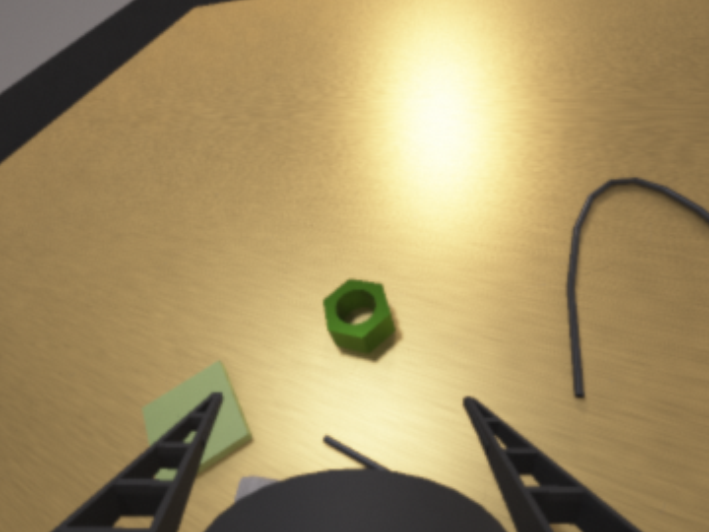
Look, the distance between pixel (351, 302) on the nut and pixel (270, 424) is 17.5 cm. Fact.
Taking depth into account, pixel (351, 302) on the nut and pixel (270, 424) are 17.5 cm apart.
